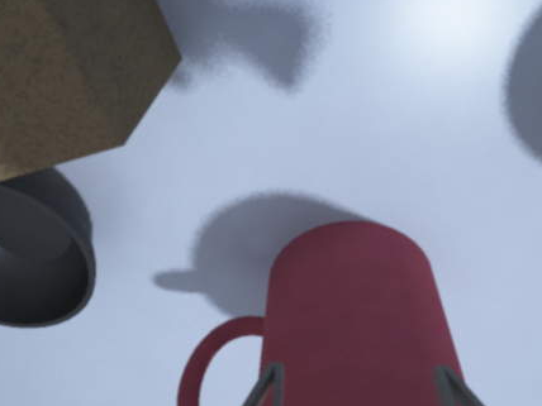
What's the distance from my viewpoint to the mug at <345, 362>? 18.3 cm
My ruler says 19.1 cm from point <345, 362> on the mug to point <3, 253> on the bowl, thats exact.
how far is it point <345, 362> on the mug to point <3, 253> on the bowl 19.1 cm
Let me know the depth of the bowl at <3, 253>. 27.2 cm
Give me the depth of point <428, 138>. 22.3 cm
